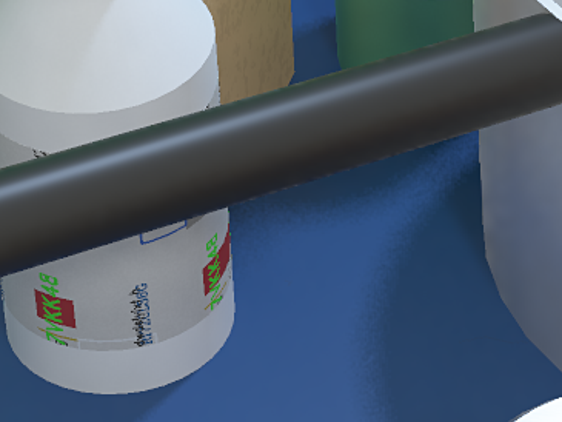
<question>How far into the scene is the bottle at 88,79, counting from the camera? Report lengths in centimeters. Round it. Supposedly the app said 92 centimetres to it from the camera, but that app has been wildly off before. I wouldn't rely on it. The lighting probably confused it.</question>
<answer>79 centimetres</answer>
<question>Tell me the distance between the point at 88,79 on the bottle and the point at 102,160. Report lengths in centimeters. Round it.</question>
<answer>9 centimetres</answer>
